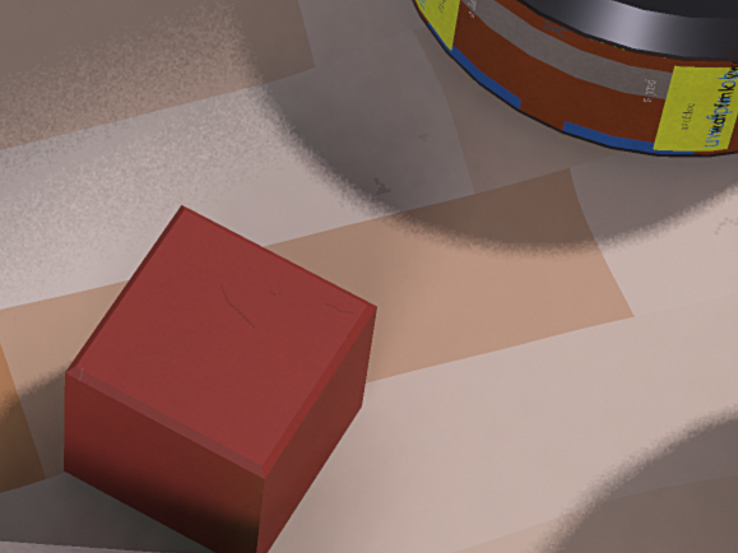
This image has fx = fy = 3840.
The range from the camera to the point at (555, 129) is 573mm.
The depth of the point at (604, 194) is 573mm.
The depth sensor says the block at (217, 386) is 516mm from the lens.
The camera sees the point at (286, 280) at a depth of 525mm.
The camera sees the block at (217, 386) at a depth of 516mm.
